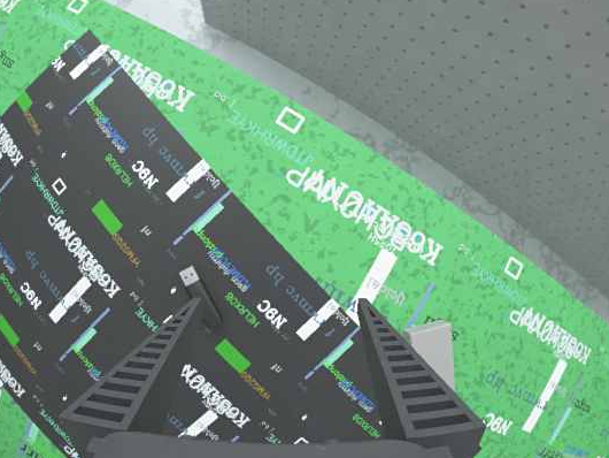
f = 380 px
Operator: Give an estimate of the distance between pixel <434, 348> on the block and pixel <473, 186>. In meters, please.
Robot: 0.87
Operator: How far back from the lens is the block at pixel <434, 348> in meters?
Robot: 0.291
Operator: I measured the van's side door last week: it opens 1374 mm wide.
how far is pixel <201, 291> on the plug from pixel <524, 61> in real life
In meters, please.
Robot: 0.573
